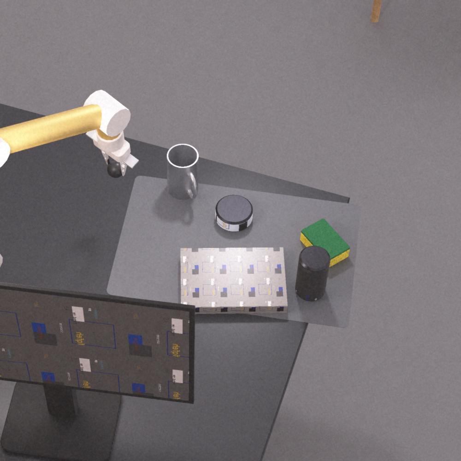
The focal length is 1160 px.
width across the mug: 7 centimeters
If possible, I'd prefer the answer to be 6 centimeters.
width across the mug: 7 centimeters
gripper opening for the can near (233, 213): 8 centimeters
